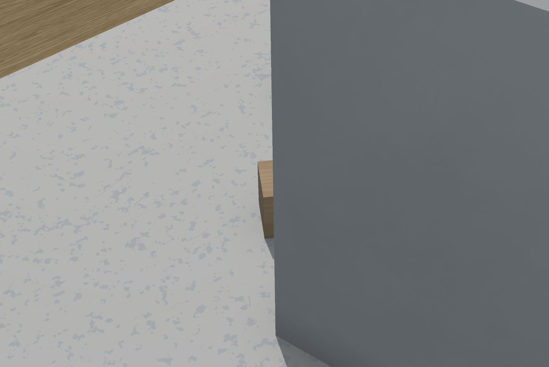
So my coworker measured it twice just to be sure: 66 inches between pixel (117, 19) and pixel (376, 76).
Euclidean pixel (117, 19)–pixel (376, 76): 66 inches
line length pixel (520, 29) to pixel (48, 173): 16.2 inches
